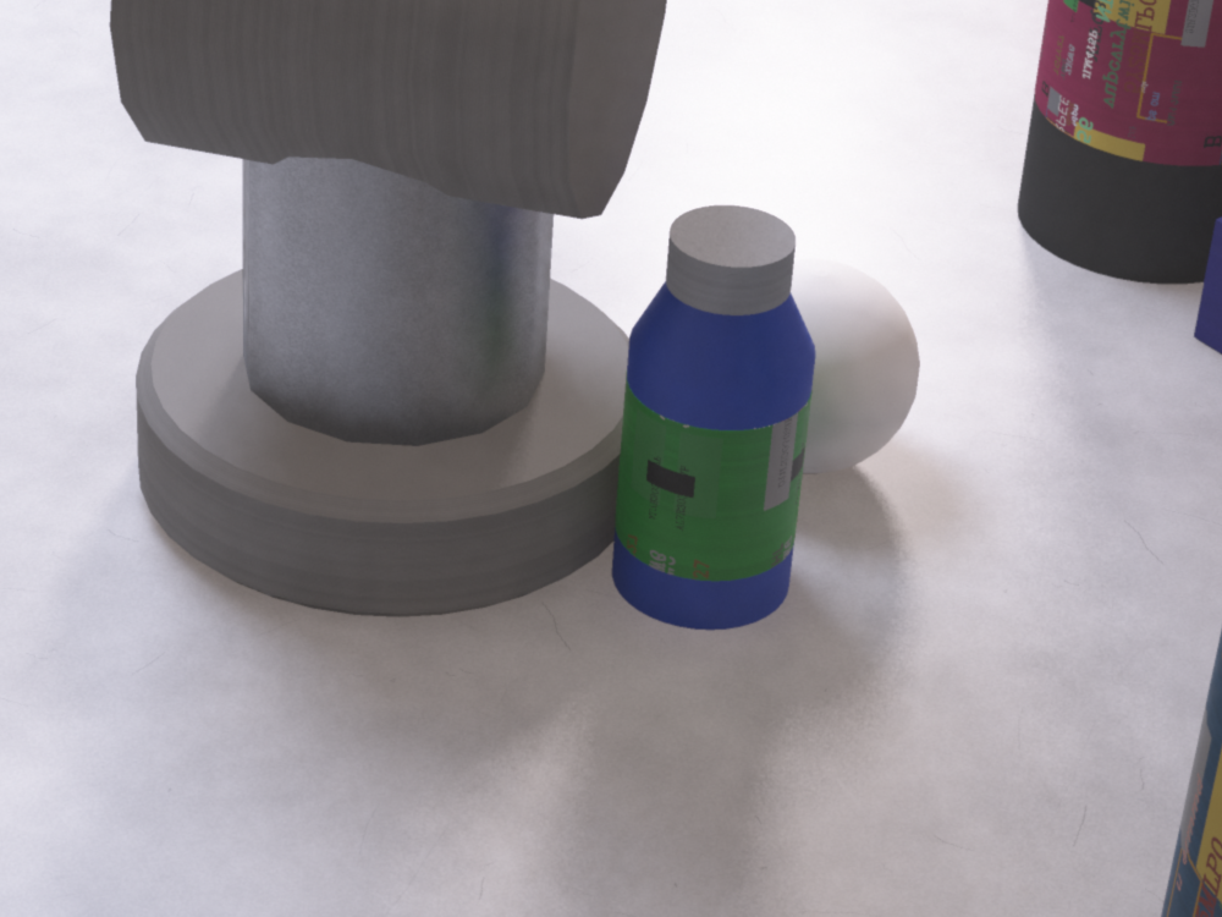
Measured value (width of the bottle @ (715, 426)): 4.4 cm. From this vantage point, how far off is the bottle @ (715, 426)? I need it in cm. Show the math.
Actual span = 4.4 cm (from the question)
Edges: (623, 407), (807, 426)
Span in the image = sqrt((807 - 623)**2 + (426 - 407)**2) = 185 px
Focal length ~ 3030 px
Distance = focal length * actual span / span in the image = 3030 * 4.4 / 185 = 72.1 cm
